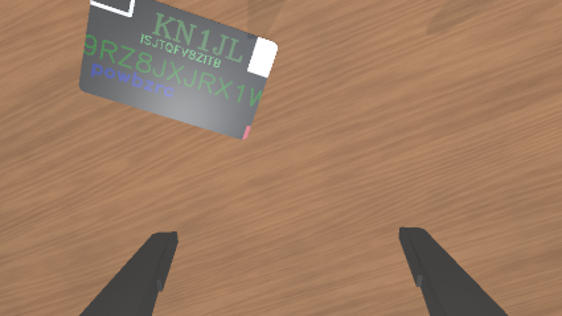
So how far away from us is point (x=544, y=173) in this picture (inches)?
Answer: 9.6 inches.
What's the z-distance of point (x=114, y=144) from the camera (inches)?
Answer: 9.2 inches.
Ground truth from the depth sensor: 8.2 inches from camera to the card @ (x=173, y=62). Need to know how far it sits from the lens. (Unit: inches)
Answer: 8.2 inches.
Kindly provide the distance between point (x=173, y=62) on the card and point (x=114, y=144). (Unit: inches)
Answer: 2.2 inches.
